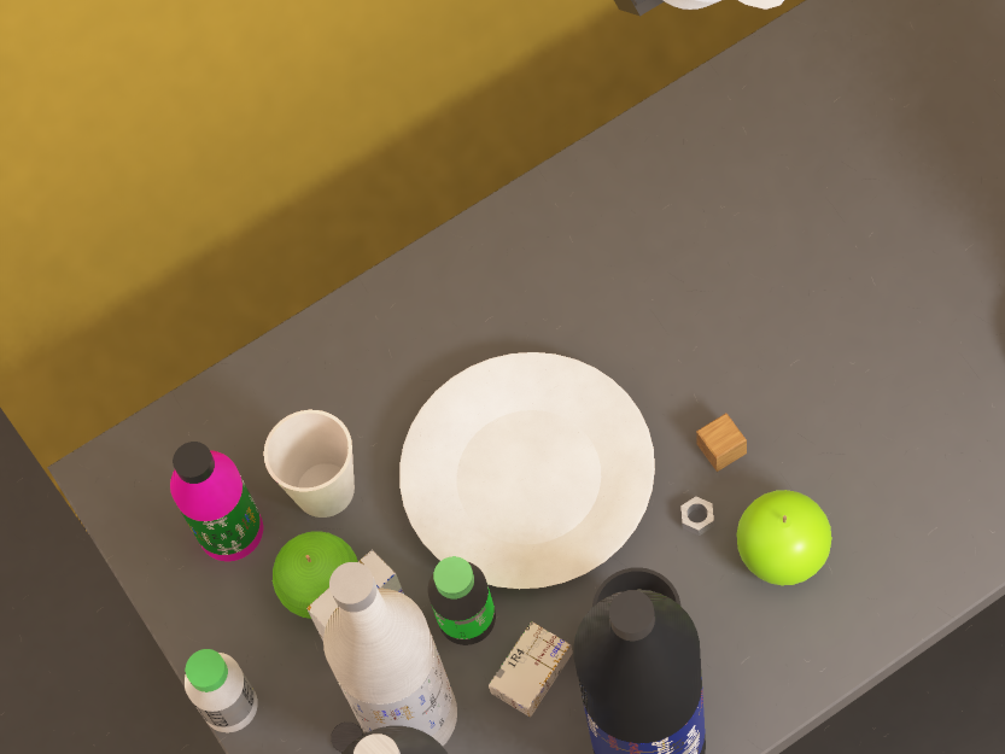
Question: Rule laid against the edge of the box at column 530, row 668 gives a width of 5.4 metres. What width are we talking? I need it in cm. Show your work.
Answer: 5.4 metres can't be right, so I'll go by the picture.
Distance ≈ 181.7 cm
Edges: (509, 655), (552, 682)
Apparent size = sqrt((552 - 509)^2 + (682 - 655)^2) = 51 px
Focal length ≈ 2310 px
Actual size = distance * apparent size / focal length = 181.7 * 51 / 2310 = 4.0 cm
